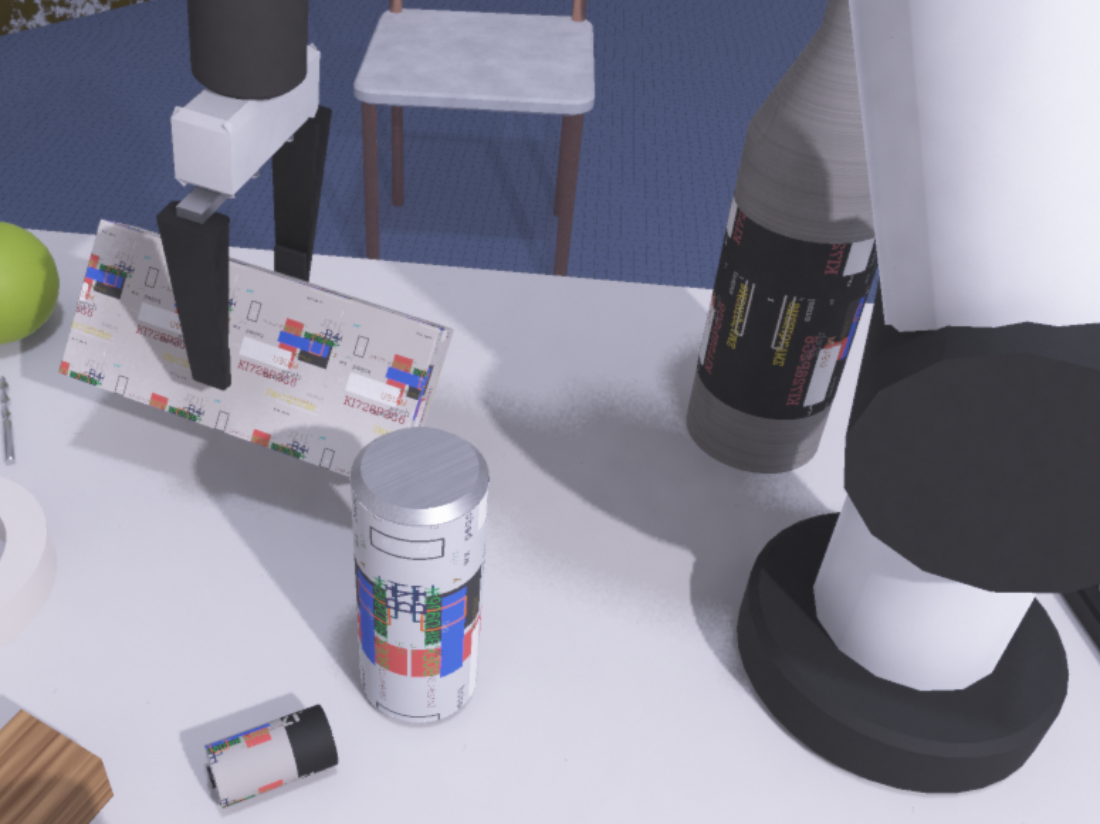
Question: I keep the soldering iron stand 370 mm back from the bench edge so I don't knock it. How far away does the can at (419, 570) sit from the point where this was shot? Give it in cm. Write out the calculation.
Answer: Actual size ≈ 5.0 cm
Edges: (355, 575), (483, 575)
Size in pixels = 483 - 355 = 128 px
Focal length ≈ 1060 px
Depth = focal length × actual size / size in pixels = 1060 × 5.0 / 128 = 41.4 cm
